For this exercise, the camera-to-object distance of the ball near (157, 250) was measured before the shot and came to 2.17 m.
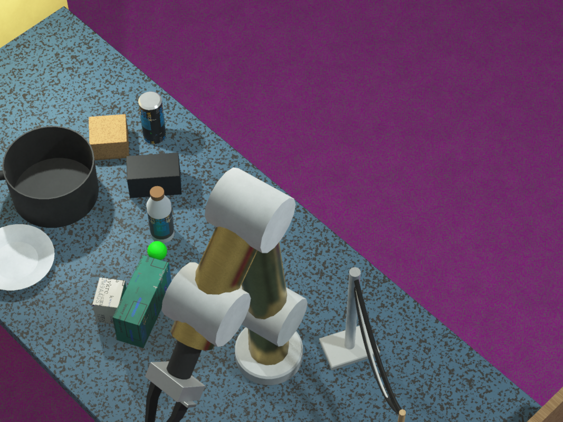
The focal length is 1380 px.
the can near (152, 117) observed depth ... 2.26 m
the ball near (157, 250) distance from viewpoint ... 2.17 m
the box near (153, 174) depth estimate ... 2.23 m
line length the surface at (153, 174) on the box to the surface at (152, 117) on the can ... 0.1 m
